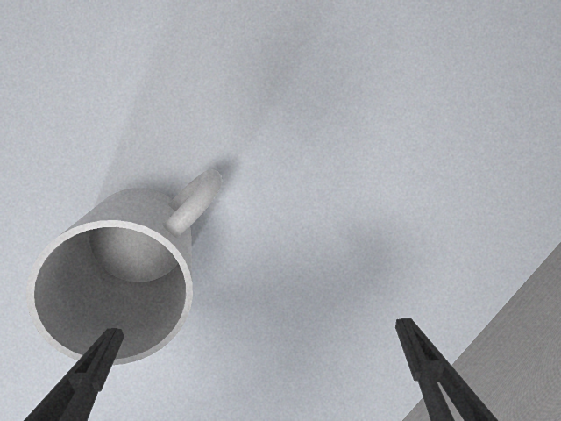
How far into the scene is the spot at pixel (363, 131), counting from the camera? Approx. 11.2in.
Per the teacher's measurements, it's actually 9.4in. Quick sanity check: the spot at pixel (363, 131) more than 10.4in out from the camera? No.
